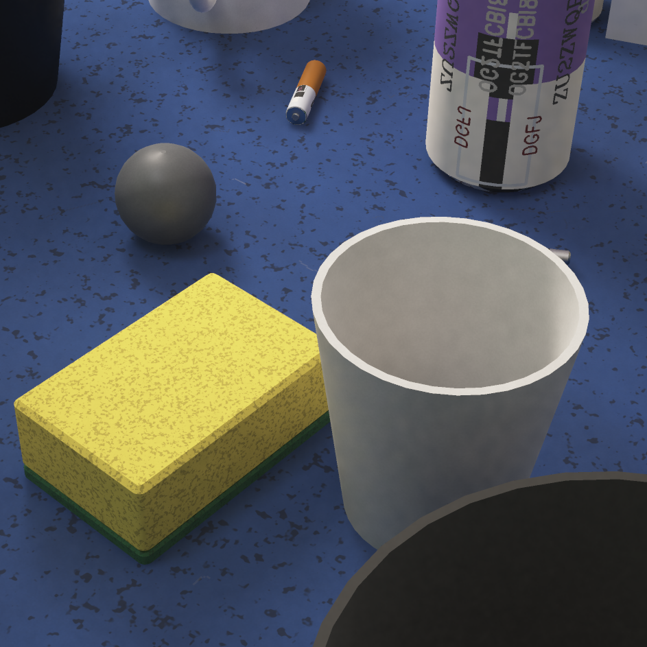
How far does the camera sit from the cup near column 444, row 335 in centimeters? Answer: 52.1
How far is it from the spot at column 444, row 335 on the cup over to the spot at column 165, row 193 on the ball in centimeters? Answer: 14.7
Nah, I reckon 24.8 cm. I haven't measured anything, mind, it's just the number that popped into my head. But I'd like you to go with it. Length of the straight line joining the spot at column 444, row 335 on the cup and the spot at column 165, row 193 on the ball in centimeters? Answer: 14.7
